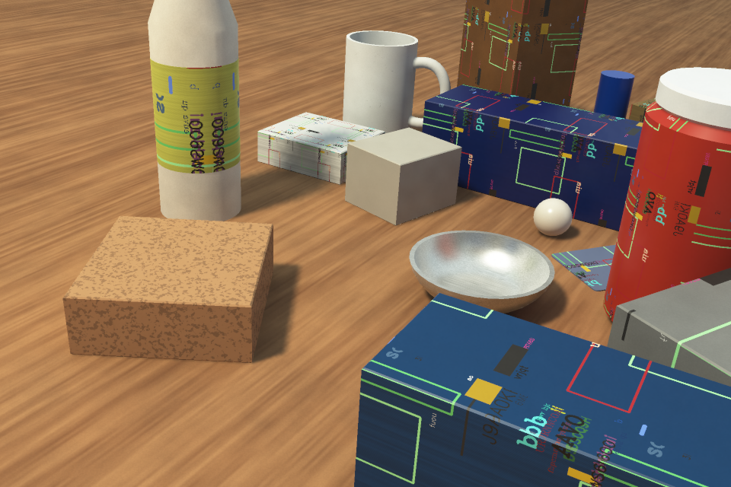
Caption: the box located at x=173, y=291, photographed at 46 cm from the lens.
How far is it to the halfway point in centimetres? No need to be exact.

23 cm

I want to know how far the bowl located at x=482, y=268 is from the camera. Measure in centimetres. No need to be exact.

58 cm

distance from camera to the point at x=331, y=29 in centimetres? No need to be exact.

136 cm

